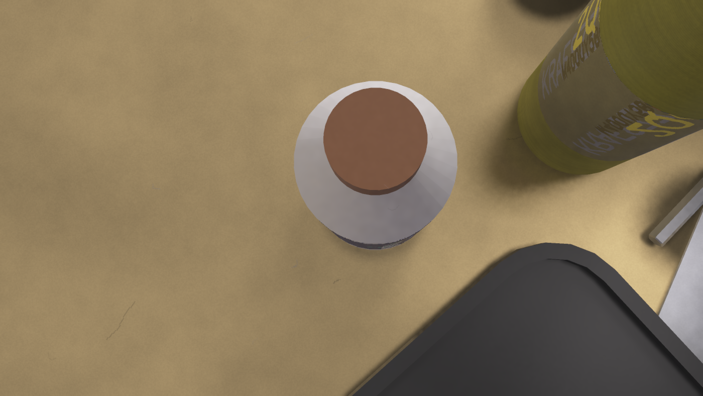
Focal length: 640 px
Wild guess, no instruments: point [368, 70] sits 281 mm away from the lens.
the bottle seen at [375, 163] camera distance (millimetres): 184
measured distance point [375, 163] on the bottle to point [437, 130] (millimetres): 38
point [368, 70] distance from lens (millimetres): 318
